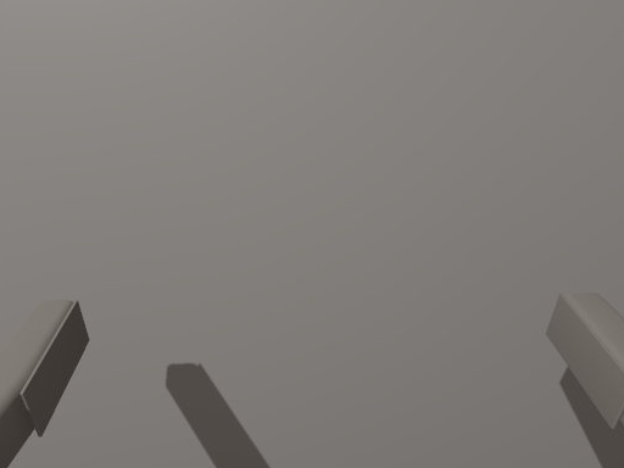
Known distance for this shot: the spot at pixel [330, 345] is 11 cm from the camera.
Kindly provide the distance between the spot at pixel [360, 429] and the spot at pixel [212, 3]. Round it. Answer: 10 cm
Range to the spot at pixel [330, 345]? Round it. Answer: 11 cm
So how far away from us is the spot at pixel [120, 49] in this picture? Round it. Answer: 9 cm
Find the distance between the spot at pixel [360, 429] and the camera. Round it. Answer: 12 cm
